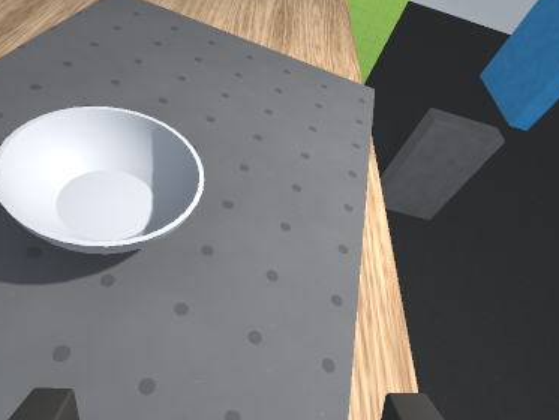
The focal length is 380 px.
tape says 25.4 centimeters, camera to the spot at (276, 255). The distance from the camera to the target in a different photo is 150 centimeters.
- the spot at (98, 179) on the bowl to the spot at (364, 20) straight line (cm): 136.1
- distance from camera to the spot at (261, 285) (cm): 23.4
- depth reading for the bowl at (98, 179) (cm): 24.3
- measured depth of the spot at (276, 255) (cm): 25.4
